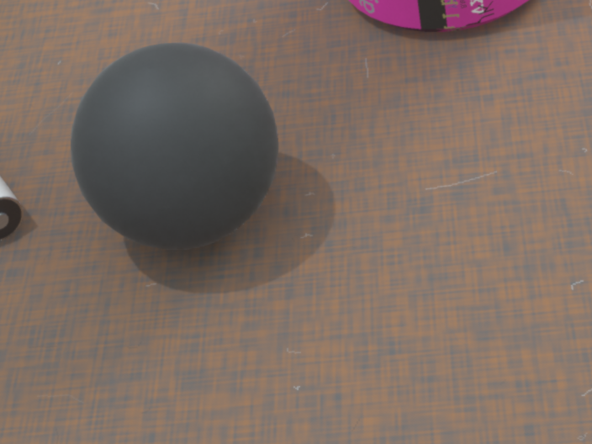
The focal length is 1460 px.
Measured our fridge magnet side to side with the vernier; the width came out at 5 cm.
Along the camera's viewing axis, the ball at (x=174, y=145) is 43.7 cm out.
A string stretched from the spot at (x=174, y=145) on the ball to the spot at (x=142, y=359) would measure 6.8 cm.
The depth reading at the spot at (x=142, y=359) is 45.2 cm.
